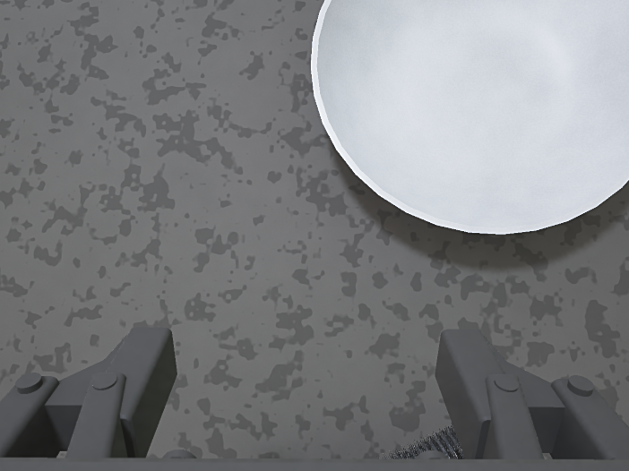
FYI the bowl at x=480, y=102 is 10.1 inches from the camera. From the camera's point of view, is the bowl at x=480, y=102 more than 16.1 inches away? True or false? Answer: False.
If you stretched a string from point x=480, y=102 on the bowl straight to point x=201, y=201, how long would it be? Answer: About 6.4 inches.
